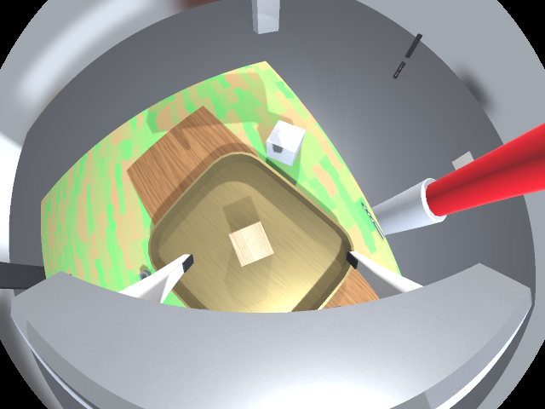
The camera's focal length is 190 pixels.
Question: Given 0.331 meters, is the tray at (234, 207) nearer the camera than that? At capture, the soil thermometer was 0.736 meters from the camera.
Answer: Yes

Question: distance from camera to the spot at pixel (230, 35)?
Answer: 1.555 meters

